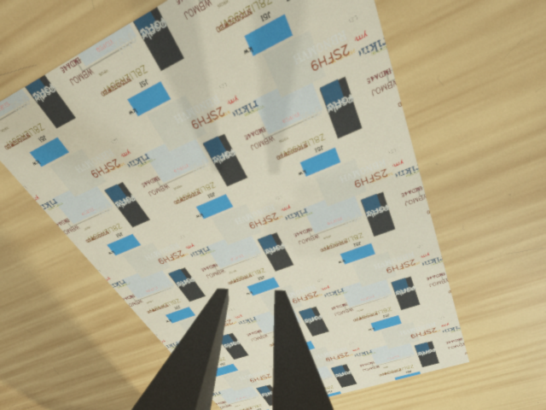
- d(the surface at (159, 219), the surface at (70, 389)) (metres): 0.202
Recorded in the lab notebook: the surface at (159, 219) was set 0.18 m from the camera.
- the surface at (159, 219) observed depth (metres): 0.18
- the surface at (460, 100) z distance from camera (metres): 0.147
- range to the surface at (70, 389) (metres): 0.257
